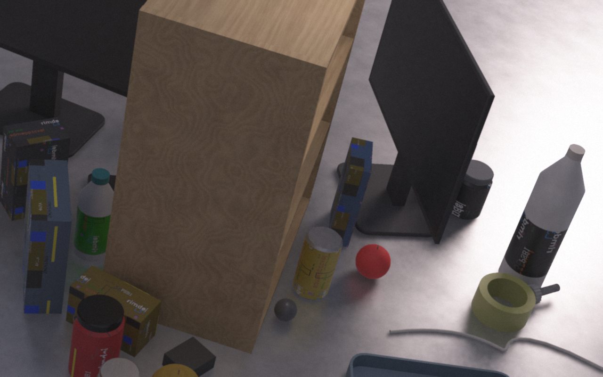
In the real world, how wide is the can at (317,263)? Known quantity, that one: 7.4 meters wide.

It looks closer to 0.07 meters, so I'd double-check that 7.4 meters.

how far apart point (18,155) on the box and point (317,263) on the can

Roughly 0.54 meters.

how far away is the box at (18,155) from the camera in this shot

Roughly 1.9 meters.

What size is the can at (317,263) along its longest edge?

Roughly 0.13 meters.

